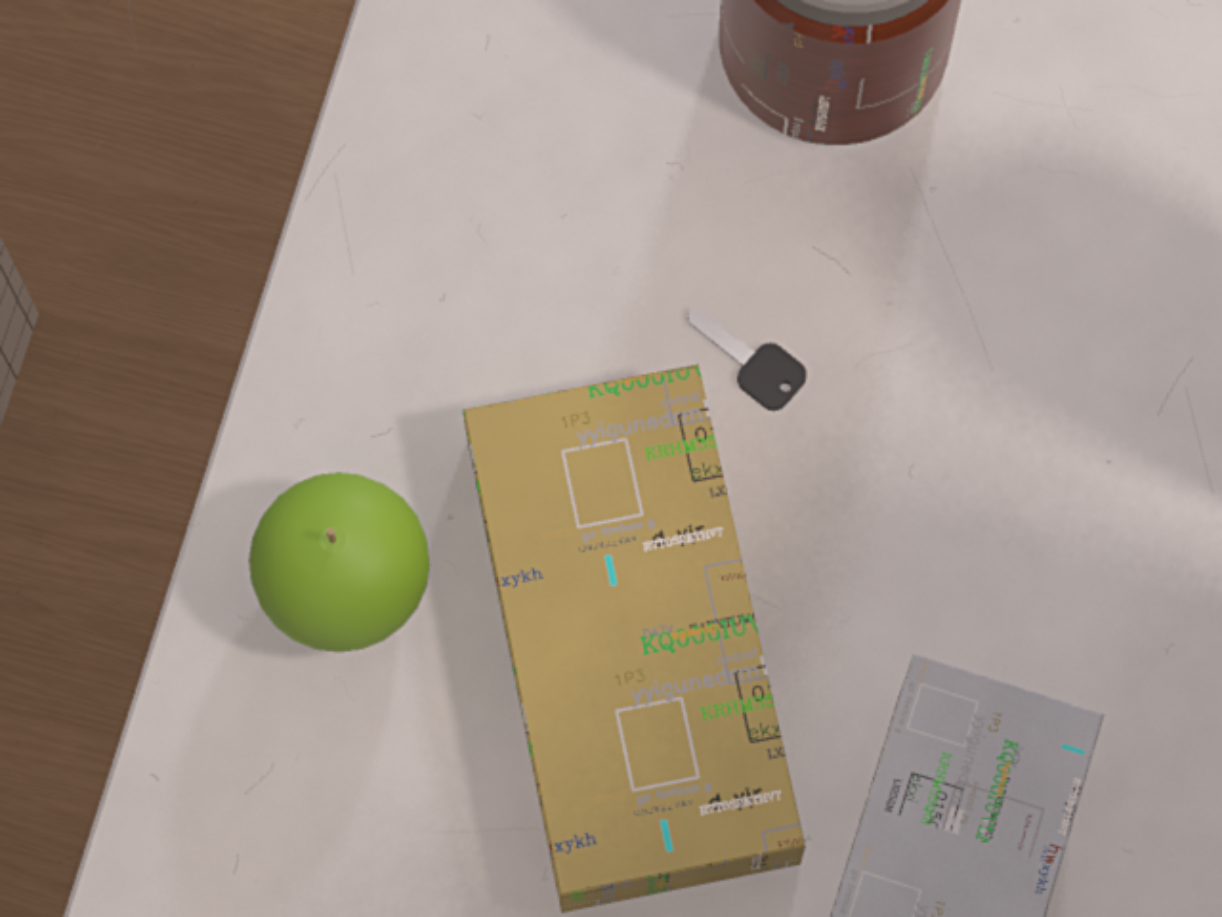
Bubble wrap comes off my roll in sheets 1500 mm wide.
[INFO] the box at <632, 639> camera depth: 1165 mm.
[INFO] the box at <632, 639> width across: 85 mm.
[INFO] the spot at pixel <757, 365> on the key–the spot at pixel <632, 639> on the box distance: 125 mm.
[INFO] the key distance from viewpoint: 1229 mm.
